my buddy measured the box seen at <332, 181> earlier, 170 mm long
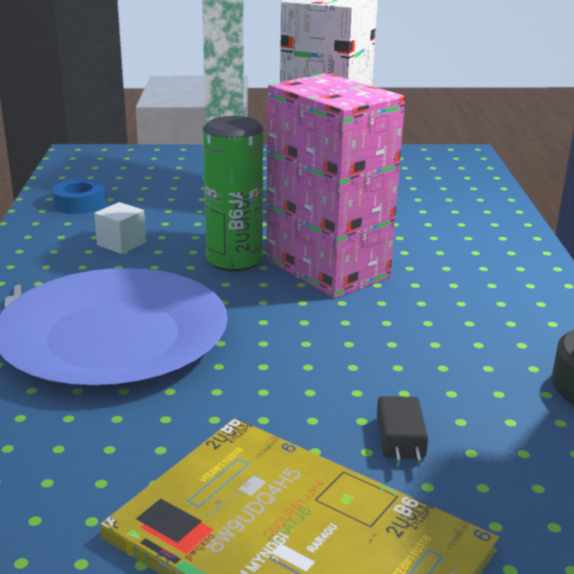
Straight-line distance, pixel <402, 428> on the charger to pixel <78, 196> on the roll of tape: 438 mm.
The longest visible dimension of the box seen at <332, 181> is 170 mm.
